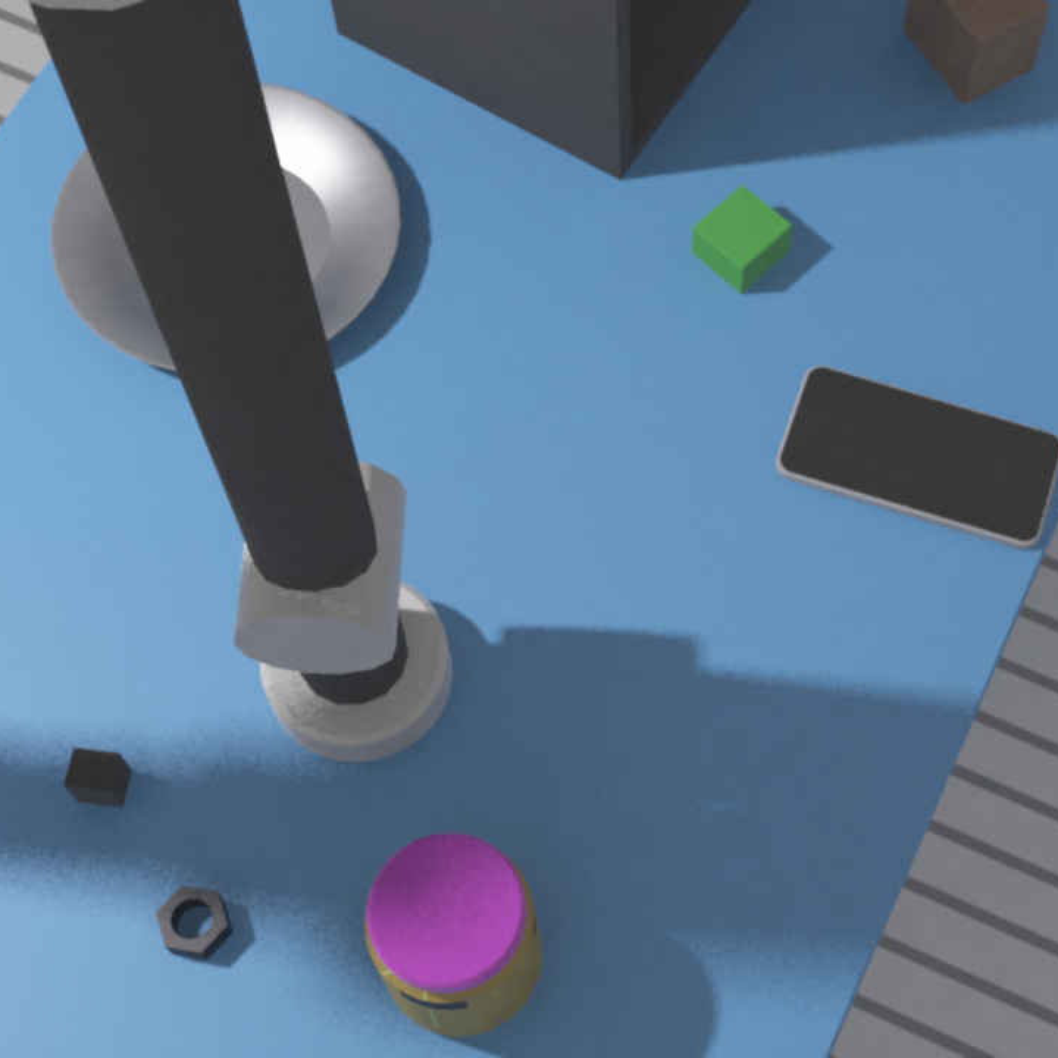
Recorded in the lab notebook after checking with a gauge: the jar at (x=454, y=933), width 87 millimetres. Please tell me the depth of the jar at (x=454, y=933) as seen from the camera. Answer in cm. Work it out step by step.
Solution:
Real size ≈ 8.7 cm (from the question)
Opposite edges: (379, 972), (531, 896)
Size in pixels = √((531 - 379)² + (972 - 896)²) = 170 px
Focal length ≈ 2090 px
Distance from the camera = focal length · real size / size in pixels = 2090 · 8.7 / 170 = 107.0 cm
